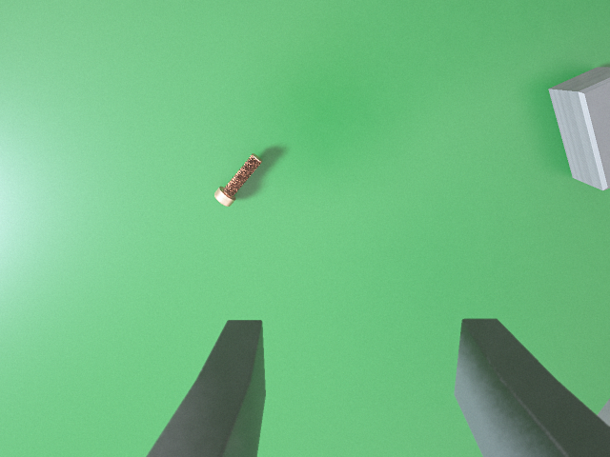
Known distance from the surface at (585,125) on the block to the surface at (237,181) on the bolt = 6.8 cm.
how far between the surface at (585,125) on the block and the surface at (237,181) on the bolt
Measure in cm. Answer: 6.8 cm
